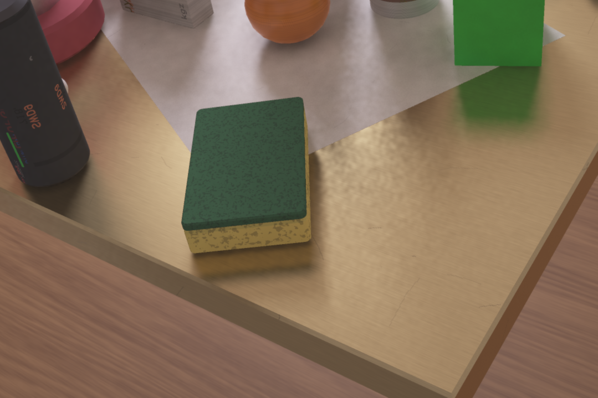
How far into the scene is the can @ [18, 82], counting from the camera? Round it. 20 in.
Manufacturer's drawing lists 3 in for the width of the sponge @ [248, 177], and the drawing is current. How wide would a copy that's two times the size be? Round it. 6 in.
